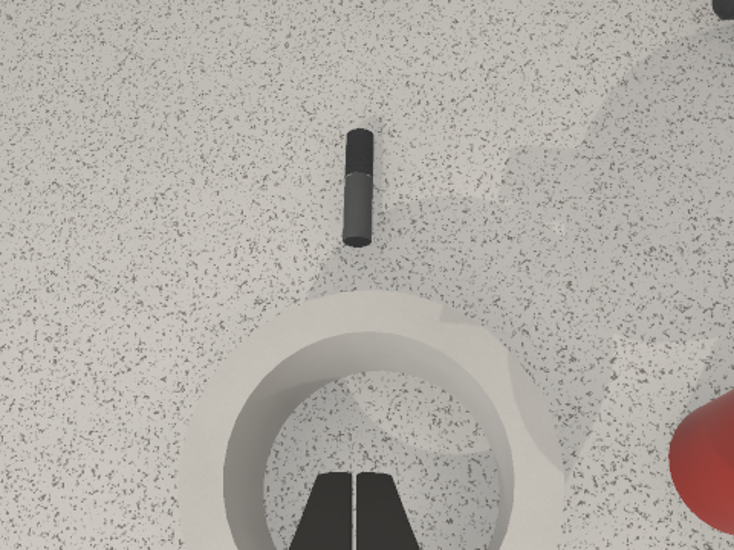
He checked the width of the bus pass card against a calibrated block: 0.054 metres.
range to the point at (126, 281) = 0.267 metres
